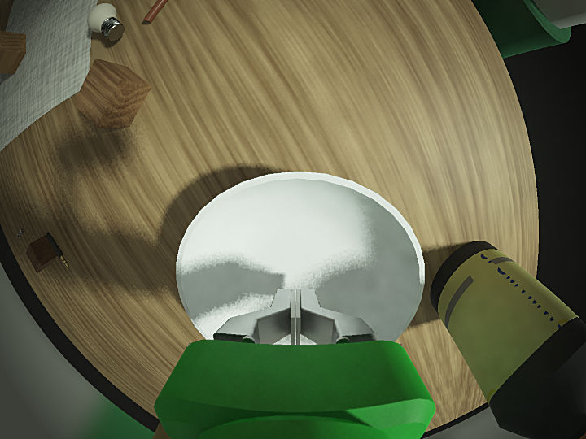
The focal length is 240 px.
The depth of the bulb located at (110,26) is 85 mm.
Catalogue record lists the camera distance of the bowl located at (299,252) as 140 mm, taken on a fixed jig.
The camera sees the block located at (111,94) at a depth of 88 mm.
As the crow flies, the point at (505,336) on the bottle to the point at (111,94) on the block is 230 mm.
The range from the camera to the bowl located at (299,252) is 140 mm.
